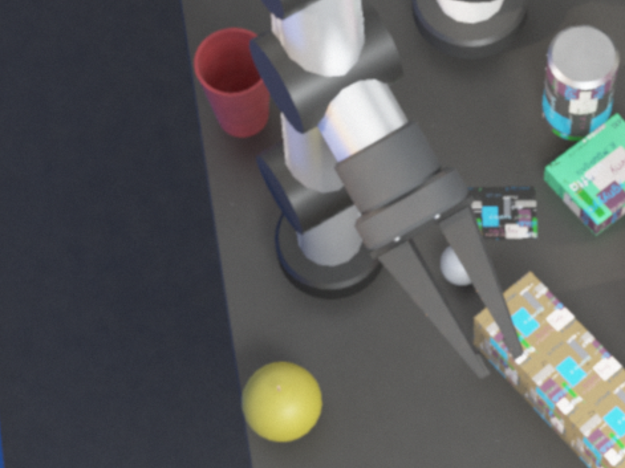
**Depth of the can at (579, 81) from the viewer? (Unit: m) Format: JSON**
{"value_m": 1.9}

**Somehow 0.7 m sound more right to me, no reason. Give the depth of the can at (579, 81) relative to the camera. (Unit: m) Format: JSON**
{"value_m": 1.9}

